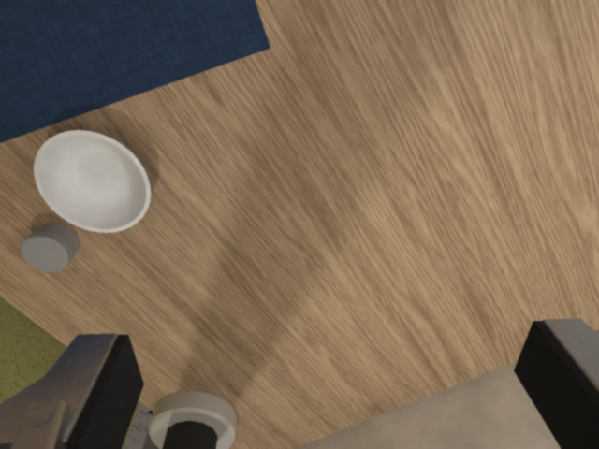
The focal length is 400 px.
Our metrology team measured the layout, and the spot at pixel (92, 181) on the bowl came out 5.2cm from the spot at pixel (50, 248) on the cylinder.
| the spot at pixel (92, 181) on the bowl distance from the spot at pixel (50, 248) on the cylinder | 5.2cm |
